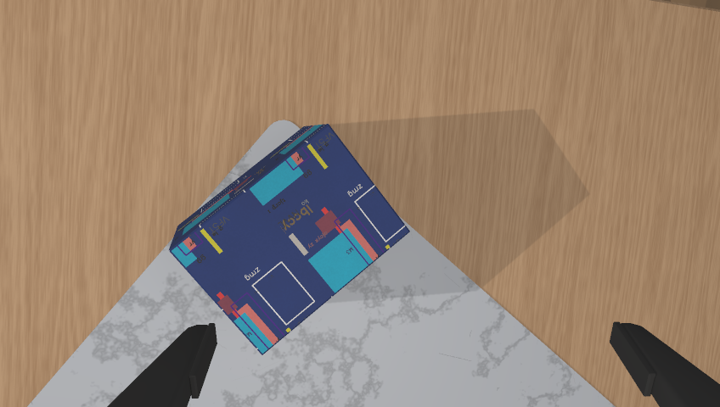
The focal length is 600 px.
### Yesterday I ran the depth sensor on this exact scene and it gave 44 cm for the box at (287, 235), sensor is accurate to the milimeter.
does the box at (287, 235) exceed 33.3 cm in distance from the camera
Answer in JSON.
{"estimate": true}

